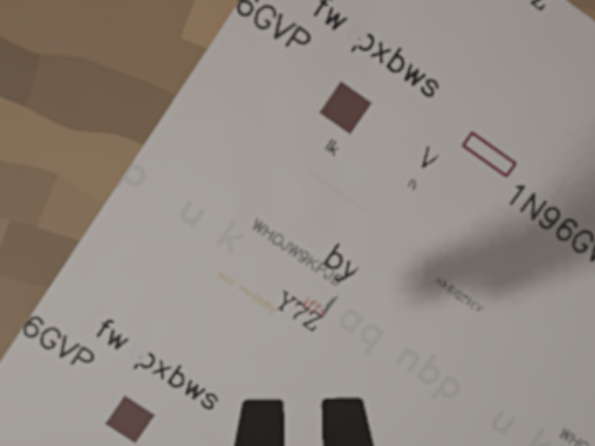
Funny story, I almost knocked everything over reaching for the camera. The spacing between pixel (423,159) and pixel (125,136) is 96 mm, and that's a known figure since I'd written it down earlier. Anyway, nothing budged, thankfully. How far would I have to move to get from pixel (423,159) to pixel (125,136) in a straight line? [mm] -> 96
